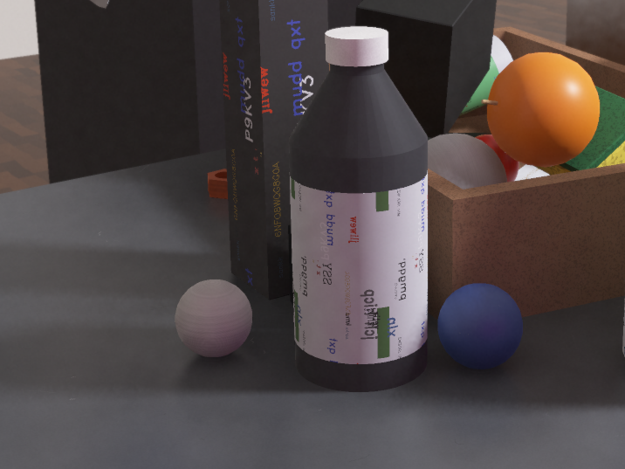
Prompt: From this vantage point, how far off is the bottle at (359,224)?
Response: Roughly 592 mm

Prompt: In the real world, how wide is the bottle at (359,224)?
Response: Roughly 66 mm

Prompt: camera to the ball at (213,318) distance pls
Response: Roughly 634 mm

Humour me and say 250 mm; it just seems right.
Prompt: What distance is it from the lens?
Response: Roughly 634 mm

